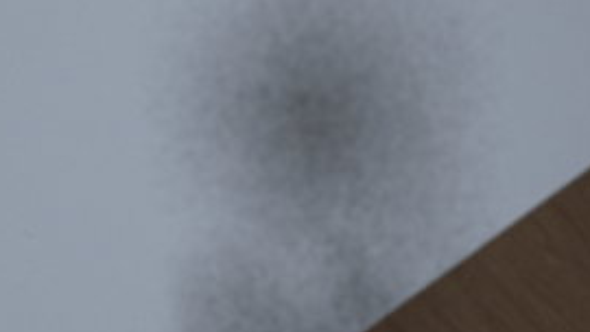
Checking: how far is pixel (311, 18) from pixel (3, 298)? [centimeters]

10.7 centimetres

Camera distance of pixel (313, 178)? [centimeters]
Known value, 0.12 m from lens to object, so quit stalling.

12 centimetres

